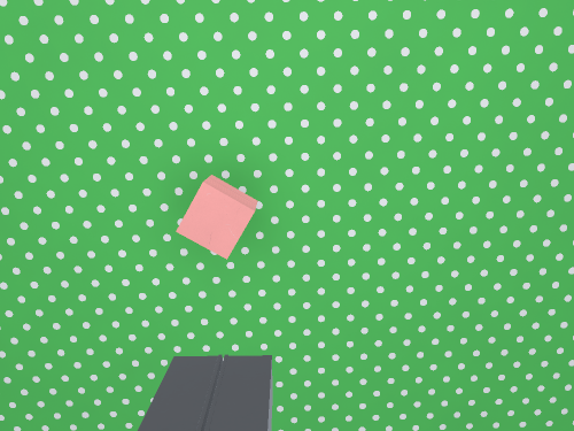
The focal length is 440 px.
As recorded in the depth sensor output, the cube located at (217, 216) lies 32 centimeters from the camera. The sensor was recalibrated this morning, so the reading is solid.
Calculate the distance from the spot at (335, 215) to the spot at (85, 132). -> about 20.9 centimeters
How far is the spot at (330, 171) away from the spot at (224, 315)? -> about 15.4 centimeters
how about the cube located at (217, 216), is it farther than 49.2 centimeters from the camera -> no
